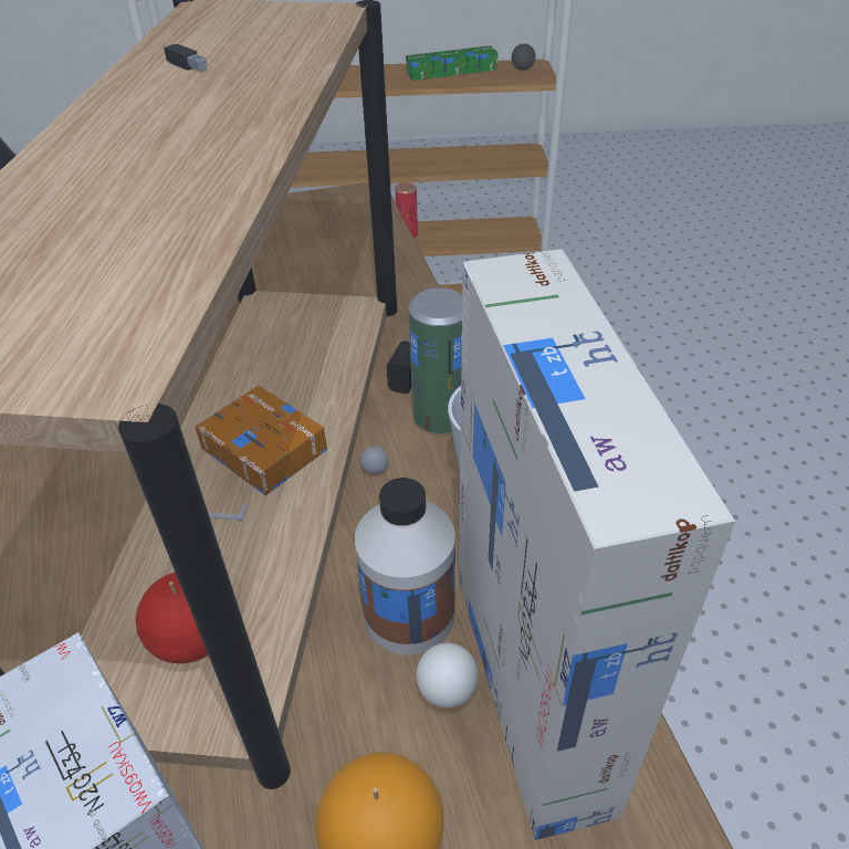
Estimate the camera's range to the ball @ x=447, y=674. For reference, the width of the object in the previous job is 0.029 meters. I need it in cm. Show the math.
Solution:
Physical span ≈ 4.1 cm
Edges: (417, 675), (478, 675)
Span in pixels = 478 − 417 = 61 px
Focal length ≈ 800 px
Distance = focal length × physical span / span in pixels = 800 × 4.1 / 61 = 53.8 cm
